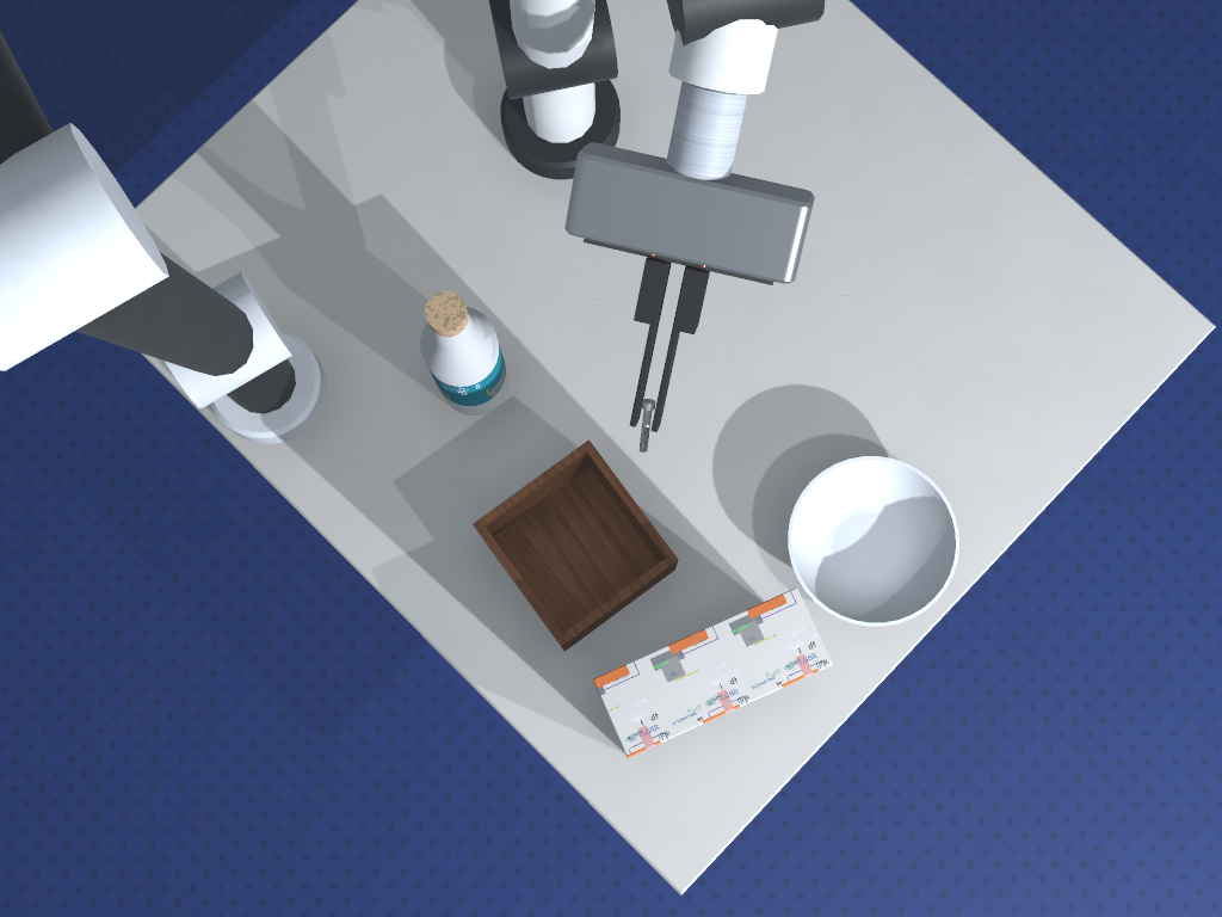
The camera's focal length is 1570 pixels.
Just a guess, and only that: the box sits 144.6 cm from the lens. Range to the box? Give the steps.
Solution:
Physical size ≈ 6.1 cm
Opposite edges: (694, 633), (730, 711)
Apparent size = √((730 − 694)² + (711 − 633)²) = 86 px
Distance = focal length × physical size ÷ apparent size = 1570 × 6.1 ÷ 86 = 111.4 cm
